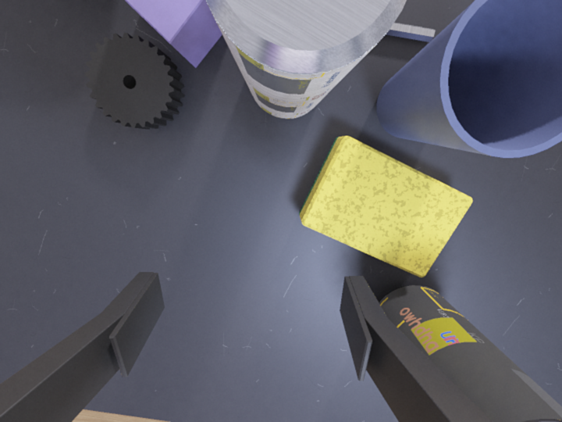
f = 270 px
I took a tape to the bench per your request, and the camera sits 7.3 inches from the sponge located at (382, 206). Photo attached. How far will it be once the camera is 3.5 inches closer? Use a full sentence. Going by the figure you gave, it's 3.8 inches.
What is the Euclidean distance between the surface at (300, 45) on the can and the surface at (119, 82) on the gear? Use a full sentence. The distance from the surface at (300, 45) on the can to the surface at (119, 82) on the gear is 6.1 inches.
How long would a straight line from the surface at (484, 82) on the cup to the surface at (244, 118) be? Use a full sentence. Measured in 3D, the distance from the surface at (484, 82) on the cup to the surface at (244, 118) is 5.8 inches.
